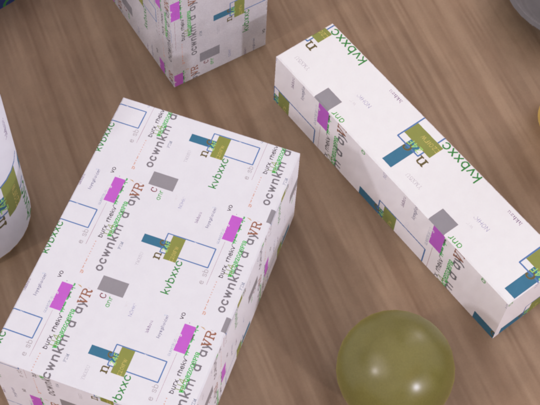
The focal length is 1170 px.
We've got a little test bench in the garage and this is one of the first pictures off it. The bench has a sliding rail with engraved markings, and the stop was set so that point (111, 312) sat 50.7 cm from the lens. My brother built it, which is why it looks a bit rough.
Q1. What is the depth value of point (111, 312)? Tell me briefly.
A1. It's 50.7 cm away.

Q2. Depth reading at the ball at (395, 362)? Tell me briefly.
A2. Depth: 50.8 cm.

